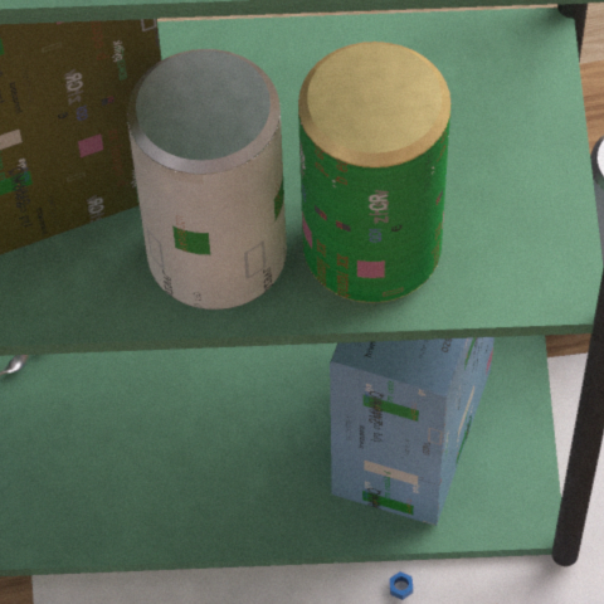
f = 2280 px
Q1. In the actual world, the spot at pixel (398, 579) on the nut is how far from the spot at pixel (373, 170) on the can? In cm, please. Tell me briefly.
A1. About 37.2 centimeters.

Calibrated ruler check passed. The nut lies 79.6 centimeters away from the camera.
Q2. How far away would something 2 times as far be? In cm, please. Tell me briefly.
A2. That would be 159.2 centimeters.

